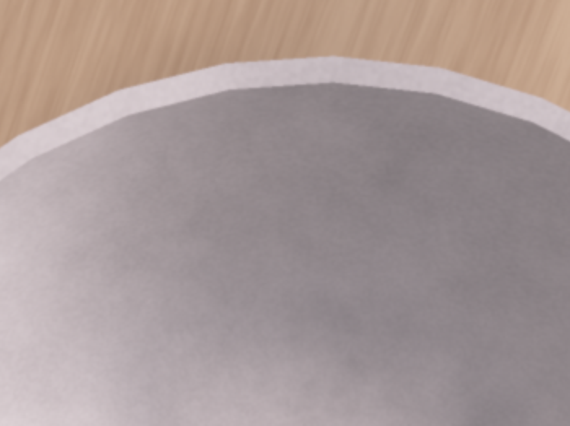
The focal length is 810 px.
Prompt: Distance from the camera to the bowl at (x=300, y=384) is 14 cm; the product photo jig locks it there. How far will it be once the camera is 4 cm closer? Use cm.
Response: 10

